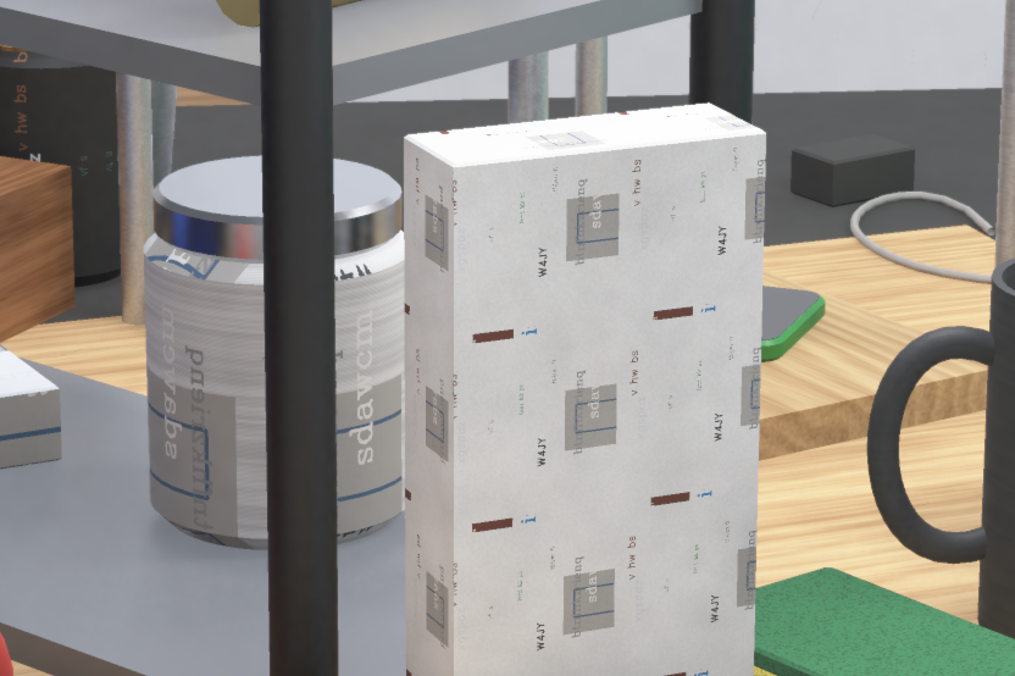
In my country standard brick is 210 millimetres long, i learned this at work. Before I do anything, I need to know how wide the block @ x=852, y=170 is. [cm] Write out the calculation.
Distance: about 175.9 cm
Endpoints: (847, 139), (858, 202)
Apparent size = sqrt((858 - 847)^2 + (202 - 139)^2) = 64 px
Focal length: about 4200 px
Real size = distance * apparent size / focal length = 175.9 * 64 / 4200 = 2.7 cm
